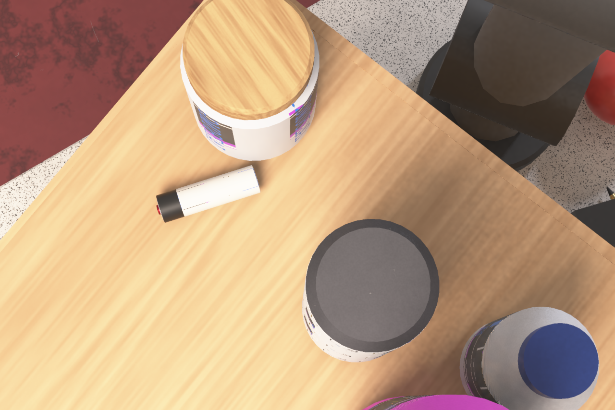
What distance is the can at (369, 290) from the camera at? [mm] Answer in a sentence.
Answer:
Relative to the camera, the can at (369, 290) sits at a depth of 502 mm.
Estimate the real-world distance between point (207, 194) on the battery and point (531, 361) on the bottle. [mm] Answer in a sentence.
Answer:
Taking depth into account, point (207, 194) on the battery and point (531, 361) on the bottle are 194 mm apart.
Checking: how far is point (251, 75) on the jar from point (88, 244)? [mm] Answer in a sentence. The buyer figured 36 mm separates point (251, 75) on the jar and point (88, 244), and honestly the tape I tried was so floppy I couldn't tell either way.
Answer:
The Euclidean distance from point (251, 75) on the jar to point (88, 244) measures 144 mm.
